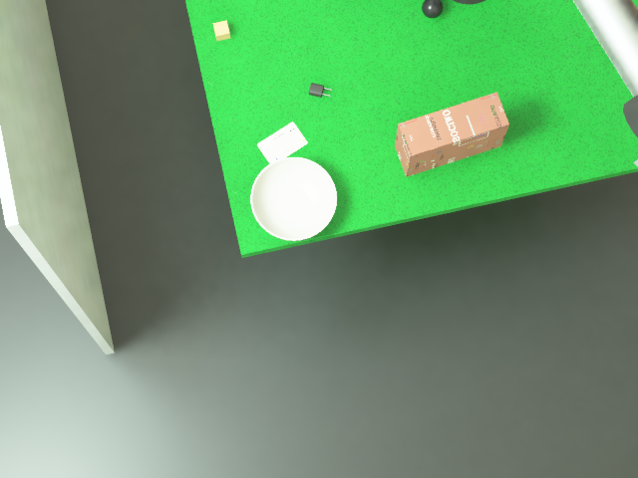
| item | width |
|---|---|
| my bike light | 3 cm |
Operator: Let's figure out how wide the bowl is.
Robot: 17 cm
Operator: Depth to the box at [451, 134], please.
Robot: 293 cm
